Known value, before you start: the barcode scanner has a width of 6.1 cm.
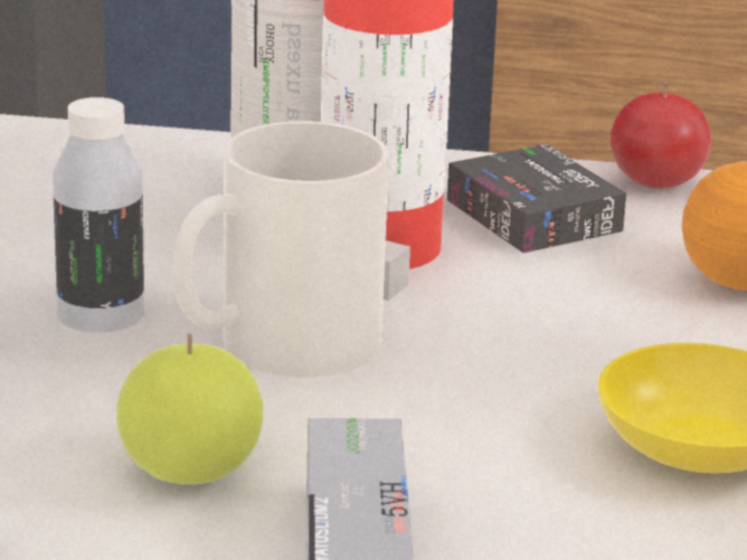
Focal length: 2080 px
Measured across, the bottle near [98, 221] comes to 5 cm.
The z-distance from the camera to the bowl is 110 cm.
